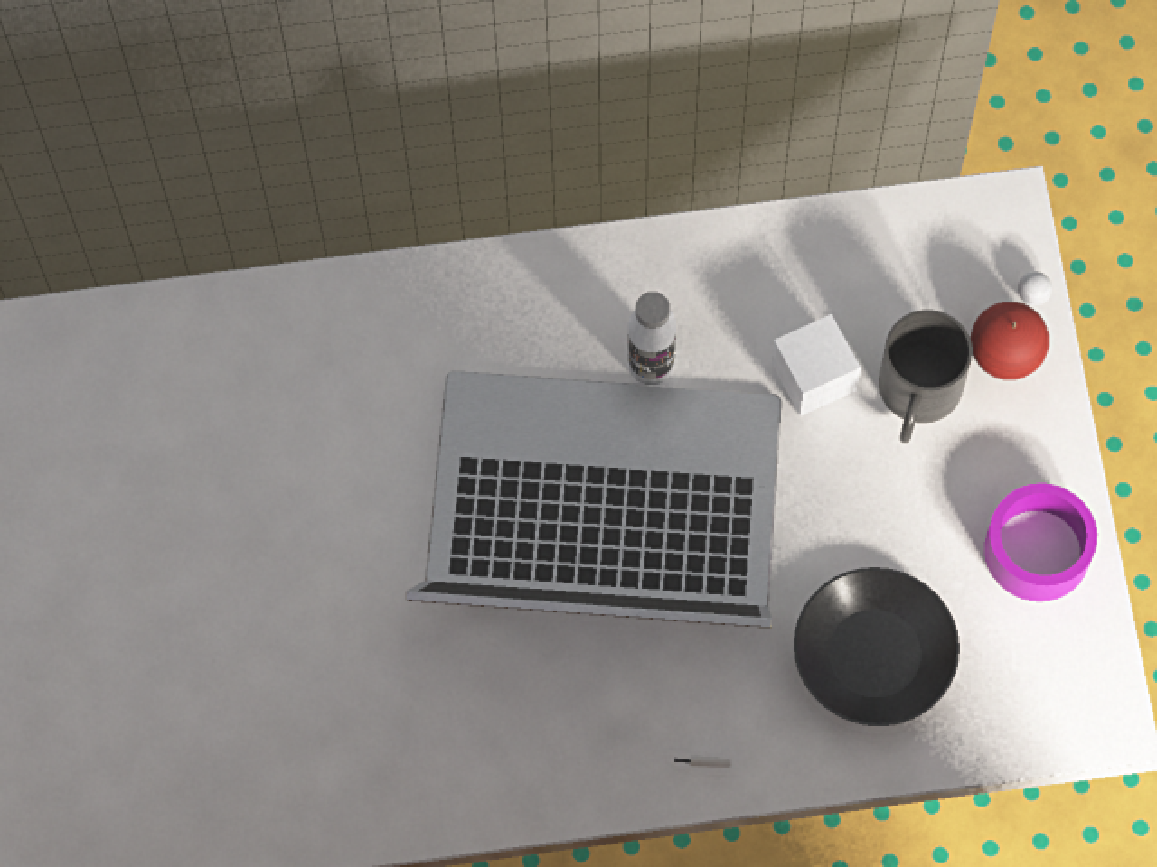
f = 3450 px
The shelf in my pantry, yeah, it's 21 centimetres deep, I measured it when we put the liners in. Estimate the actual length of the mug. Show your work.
Distance ≈ 306.7 cm
Edge pixels: (910, 439), (936, 311)
Span in pixels = √((936 - 910)² + (439 - 311)²) = 131 px
Real span = distance · span in pixels / focal length = 306.7 · 131 / 3450 = 11.6 cm
